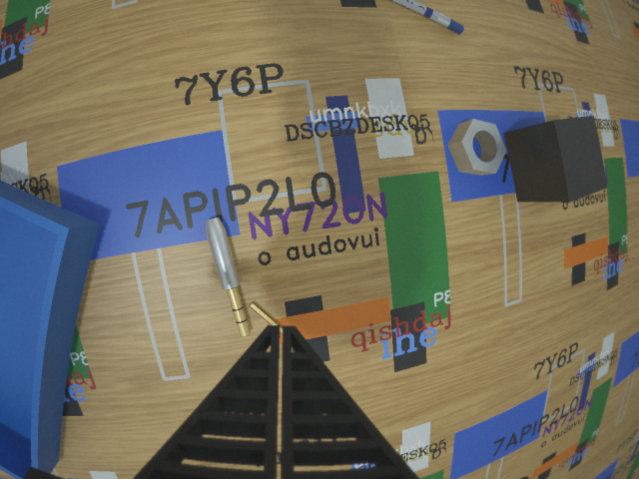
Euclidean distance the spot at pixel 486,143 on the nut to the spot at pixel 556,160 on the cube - 4.9 cm
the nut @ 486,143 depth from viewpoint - 20.8 cm
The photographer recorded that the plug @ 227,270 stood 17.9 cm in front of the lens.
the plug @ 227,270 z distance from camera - 17.9 cm
